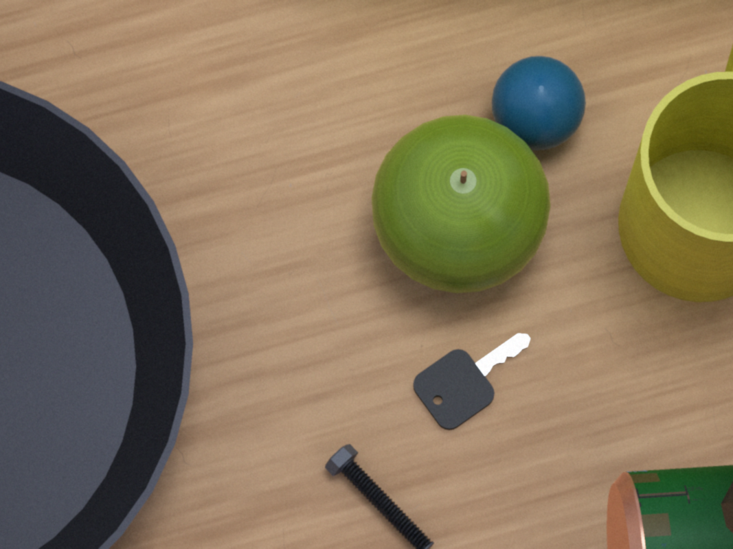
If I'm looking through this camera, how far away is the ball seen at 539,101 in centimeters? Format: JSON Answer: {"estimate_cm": 103.7}
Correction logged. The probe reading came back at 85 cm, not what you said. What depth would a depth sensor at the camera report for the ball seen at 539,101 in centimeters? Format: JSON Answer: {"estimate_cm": 85}
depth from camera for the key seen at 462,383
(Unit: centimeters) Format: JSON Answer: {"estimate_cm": 85.6}
